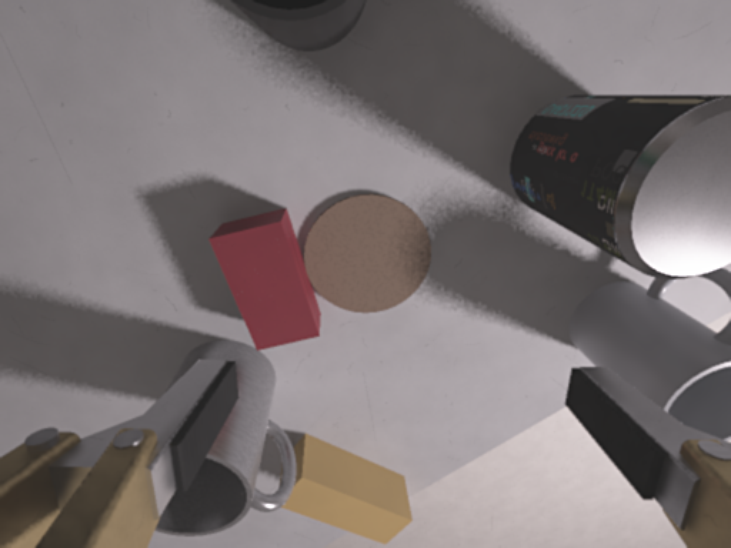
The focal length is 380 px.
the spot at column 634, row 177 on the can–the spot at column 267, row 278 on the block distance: 19 centimetres
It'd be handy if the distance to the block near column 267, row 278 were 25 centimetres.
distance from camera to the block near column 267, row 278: 24 centimetres
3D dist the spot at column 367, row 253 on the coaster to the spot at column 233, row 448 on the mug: 14 centimetres
